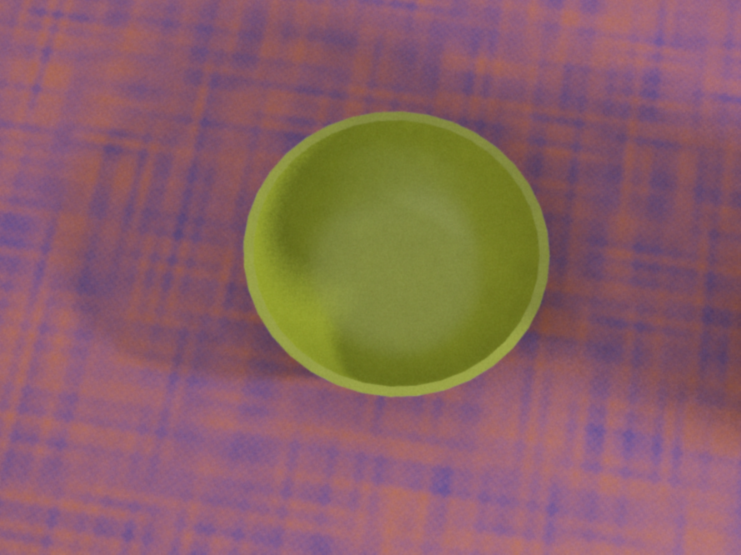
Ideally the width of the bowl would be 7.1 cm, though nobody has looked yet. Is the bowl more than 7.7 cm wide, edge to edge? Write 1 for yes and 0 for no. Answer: 1
